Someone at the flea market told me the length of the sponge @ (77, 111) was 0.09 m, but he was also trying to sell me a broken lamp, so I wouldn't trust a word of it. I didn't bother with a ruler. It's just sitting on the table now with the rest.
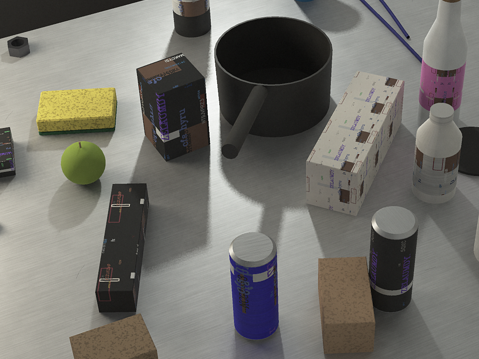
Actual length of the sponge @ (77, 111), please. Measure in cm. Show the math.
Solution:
Distance from the camera ~ 153.3 cm
Edge pixels: (37, 113), (116, 109)
Size in pixels = sqrt((116 - 37)**2 + (113 - 109)**2) = 79 px
Focal length ~ 1060 px
True size = distance from the camera * size in pixels / focal length = 153.3 * 79 / 1060 = 11.4 cm
